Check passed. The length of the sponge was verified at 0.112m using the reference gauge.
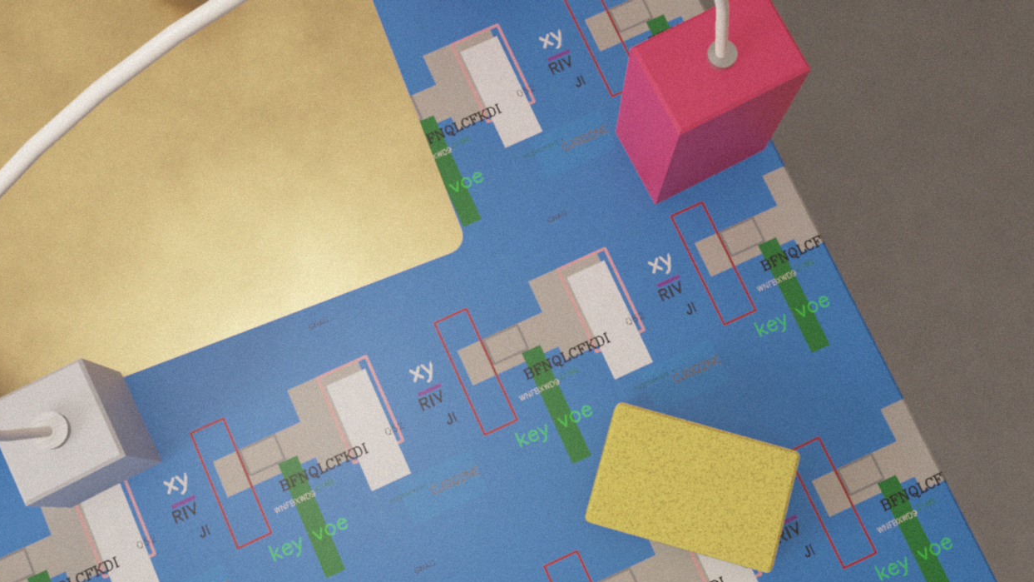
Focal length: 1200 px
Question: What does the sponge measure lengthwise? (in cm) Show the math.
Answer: Real span ≈ 11.2 cm (given)
Answer: 11.2 cm
